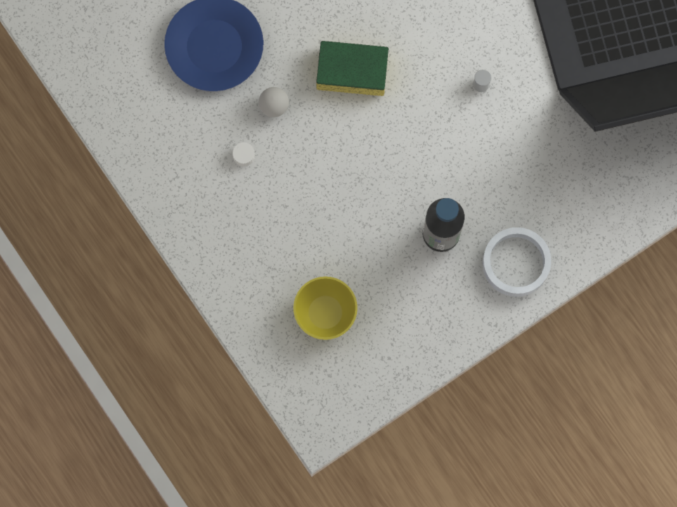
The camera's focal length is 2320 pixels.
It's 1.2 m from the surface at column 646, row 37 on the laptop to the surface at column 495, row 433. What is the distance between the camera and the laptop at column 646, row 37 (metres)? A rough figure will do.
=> ~4.1 m.
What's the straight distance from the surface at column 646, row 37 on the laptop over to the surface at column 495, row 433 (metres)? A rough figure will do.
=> 1.2 m.
